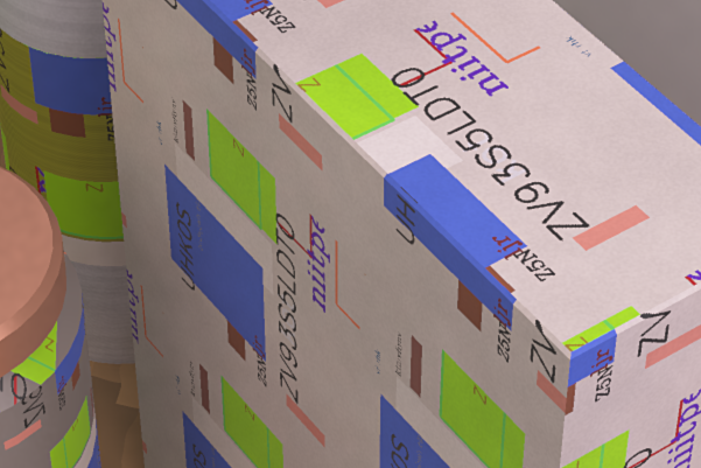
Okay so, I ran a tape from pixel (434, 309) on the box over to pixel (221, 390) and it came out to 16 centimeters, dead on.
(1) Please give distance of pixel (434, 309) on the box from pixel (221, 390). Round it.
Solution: Taking depth into account, pixel (434, 309) on the box and pixel (221, 390) are 16 centimeters apart.
